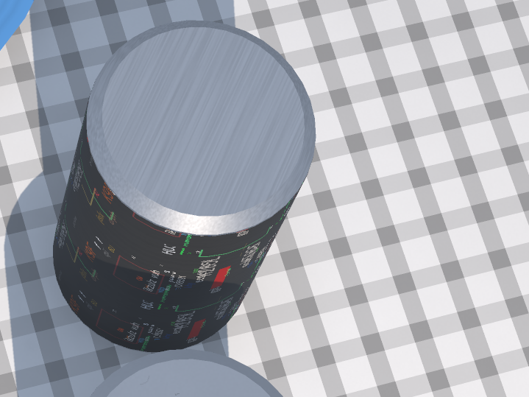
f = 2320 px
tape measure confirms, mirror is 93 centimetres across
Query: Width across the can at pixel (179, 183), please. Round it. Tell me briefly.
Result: About 7 centimetres.
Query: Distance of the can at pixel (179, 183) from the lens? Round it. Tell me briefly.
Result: Around 65 centimetres.
